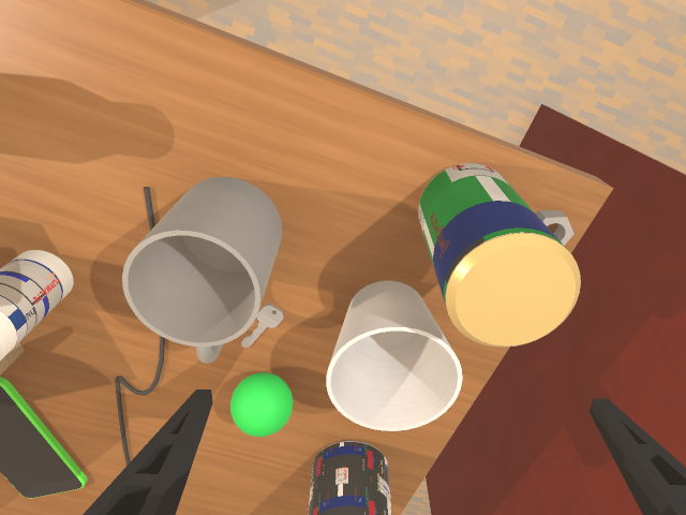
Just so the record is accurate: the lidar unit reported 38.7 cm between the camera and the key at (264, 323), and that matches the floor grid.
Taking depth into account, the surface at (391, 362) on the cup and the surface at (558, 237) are 16 cm apart.
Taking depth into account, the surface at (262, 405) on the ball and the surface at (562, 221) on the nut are 26.5 cm apart.
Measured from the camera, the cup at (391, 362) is 37.9 cm away.
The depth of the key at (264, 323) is 38.7 cm.
